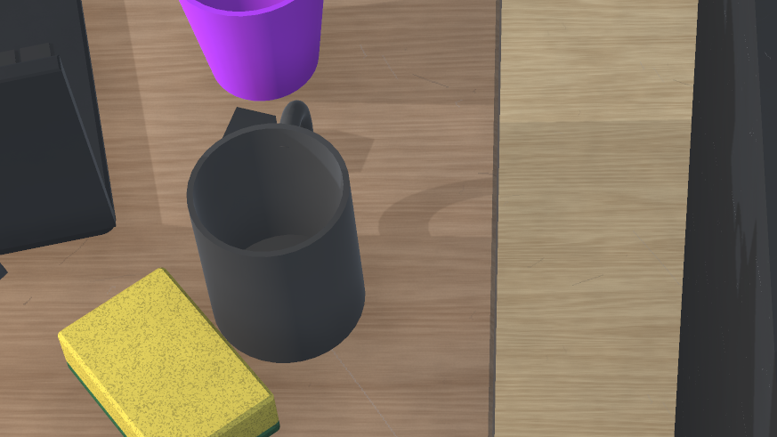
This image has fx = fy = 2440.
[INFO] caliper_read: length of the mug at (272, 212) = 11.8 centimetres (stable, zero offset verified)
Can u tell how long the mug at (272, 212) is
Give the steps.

Actual span = 11.8 cm (as stated)
Answer: 11.8 cm
